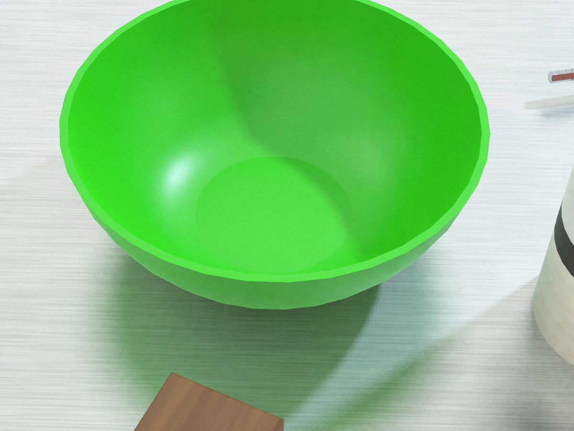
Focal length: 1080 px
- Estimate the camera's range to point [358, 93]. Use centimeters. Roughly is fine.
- approximately 45 cm
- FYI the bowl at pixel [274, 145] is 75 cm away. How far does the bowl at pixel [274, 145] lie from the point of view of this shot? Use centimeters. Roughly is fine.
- 75 cm
